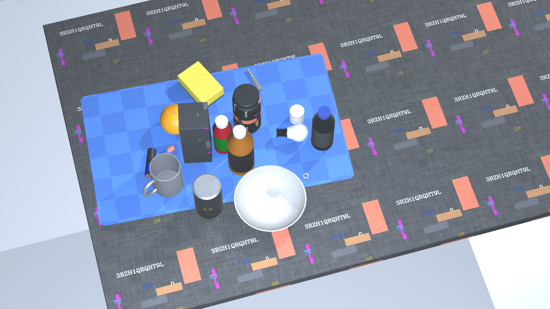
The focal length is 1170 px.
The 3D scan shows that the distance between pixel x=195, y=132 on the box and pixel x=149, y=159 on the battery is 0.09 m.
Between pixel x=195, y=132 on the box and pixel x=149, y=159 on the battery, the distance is 0.09 m.
